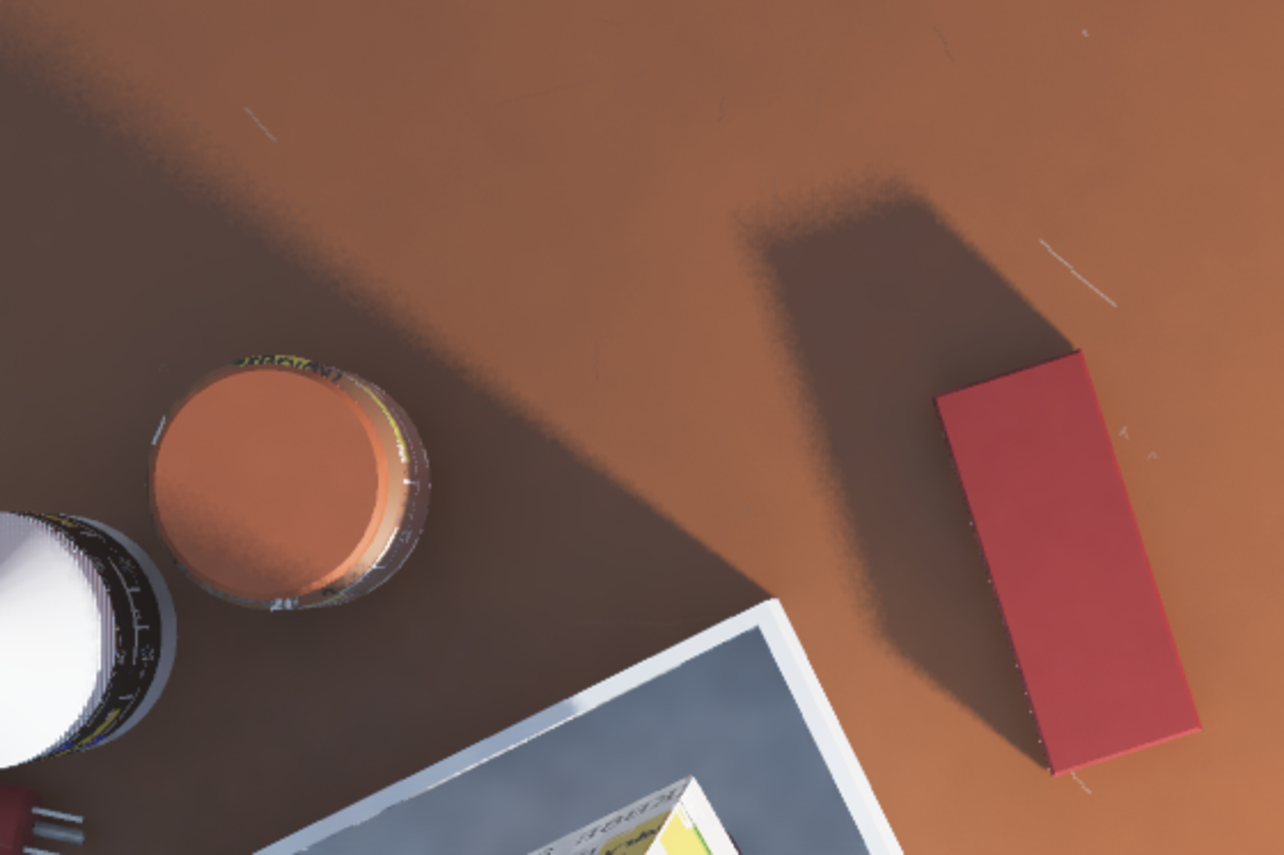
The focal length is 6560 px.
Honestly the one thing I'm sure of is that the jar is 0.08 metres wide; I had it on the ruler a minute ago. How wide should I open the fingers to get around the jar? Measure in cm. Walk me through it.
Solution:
True size ≈ 8.0 cm (as stated)
Answer: 8.0 cm
